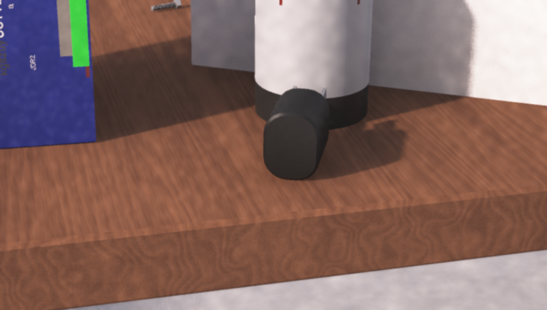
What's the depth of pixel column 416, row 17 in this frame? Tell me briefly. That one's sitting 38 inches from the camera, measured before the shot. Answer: The range from the camera to pixel column 416, row 17 is 38 inches.
